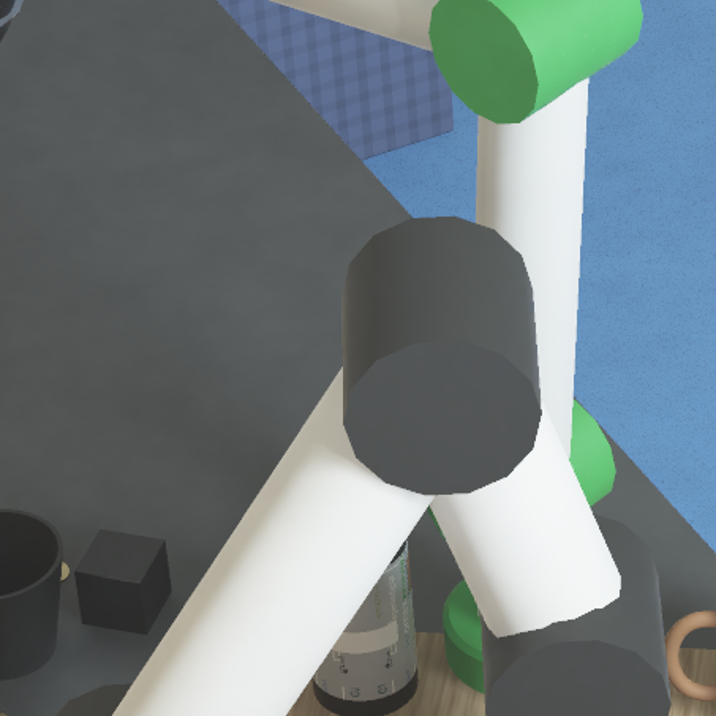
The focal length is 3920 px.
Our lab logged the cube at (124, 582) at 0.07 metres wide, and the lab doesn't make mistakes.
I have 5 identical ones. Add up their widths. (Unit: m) 0.35
